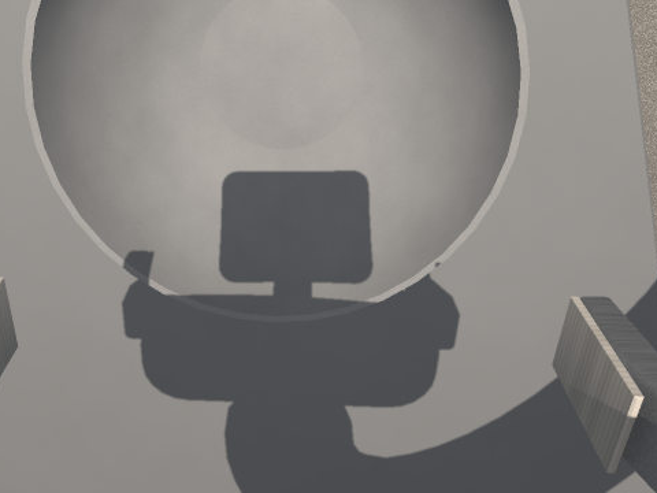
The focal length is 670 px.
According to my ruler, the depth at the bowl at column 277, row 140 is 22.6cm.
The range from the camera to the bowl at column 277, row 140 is 22.6cm.
